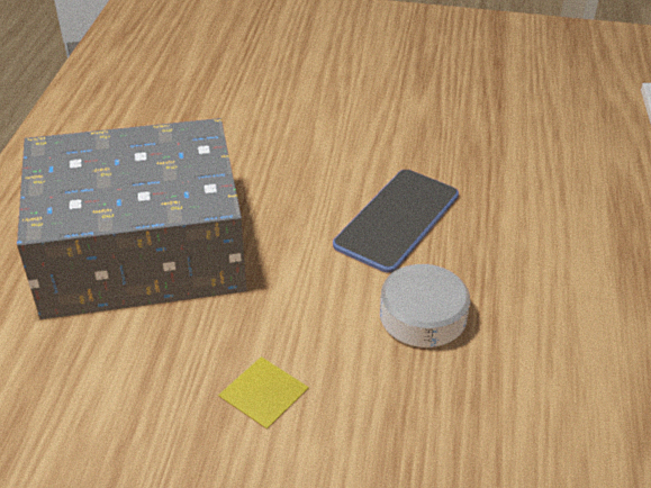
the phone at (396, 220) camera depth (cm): 97.8
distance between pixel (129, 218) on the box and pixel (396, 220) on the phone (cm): 29
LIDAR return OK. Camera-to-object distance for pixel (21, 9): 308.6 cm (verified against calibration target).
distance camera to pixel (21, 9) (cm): 308.6
